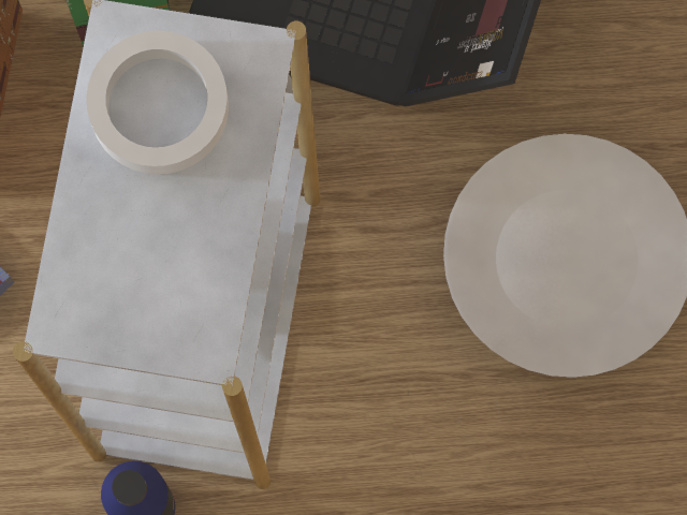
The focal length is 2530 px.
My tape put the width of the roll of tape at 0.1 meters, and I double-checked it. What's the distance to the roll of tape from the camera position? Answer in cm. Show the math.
Actual size = 10.0 cm (from the question)
Endpoints: (89, 119), (225, 85)
Size in pixels = sqrt((225 - 89)**2 + (119 - 85)**2) = 140 px
Depth = focal length * actual size / size in pixels = 2530 * 10.0 / 140 = 180.7 cm
